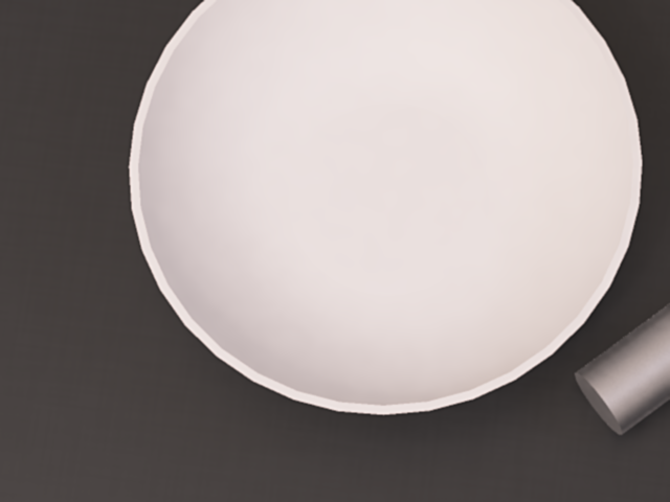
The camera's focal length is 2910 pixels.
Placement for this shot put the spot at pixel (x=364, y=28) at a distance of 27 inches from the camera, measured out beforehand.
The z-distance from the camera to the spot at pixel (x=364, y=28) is 27 inches.
